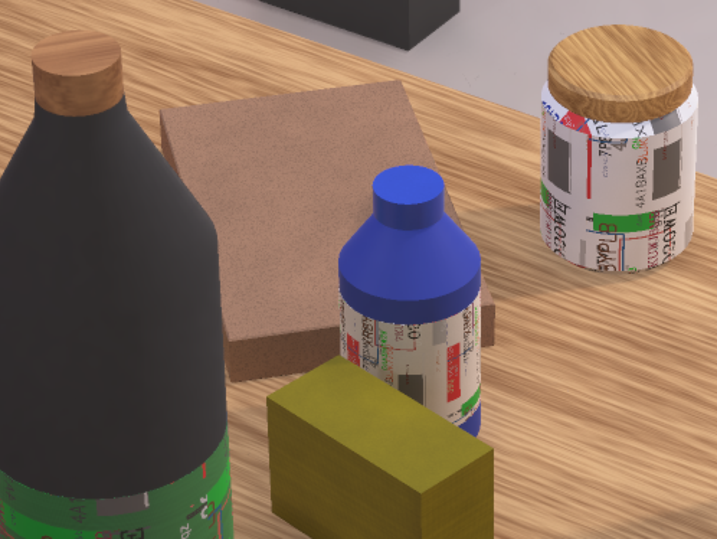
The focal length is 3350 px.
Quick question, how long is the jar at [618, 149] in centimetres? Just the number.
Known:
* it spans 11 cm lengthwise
11
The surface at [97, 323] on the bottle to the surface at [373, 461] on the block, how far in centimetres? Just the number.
22.6
